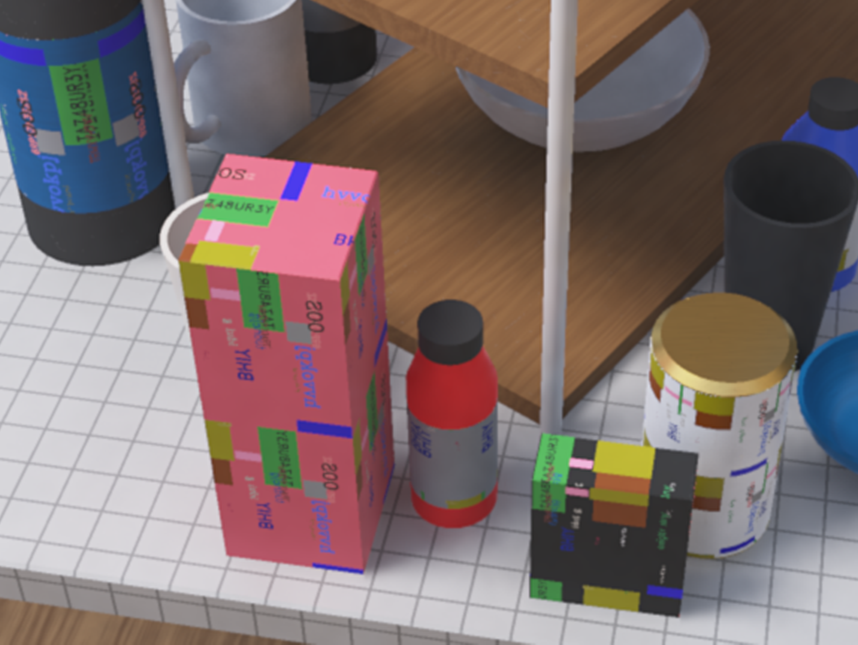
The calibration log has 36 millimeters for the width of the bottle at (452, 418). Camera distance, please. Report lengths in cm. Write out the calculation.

Real size = 3.6 cm (from the question)
Edges: (407, 413), (497, 413)
Size in pixels = 497 − 407 = 90 px
Focal length ≈ 1770 px
Distance from the camera = focal length × real size / size in pixels = 1770 × 3.6 / 90 = 70.8 cm
